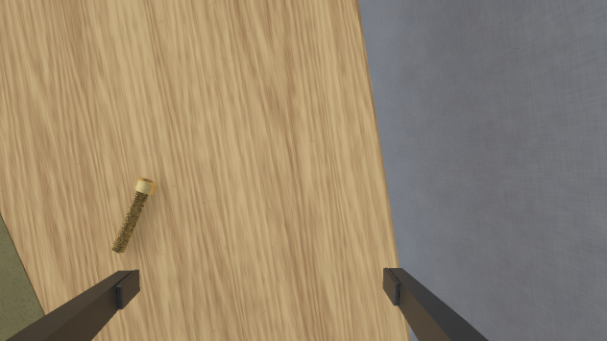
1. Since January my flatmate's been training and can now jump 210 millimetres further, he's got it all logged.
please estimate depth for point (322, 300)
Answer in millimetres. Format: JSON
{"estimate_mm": 171}
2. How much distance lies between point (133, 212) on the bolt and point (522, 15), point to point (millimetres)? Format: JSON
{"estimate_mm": 348}
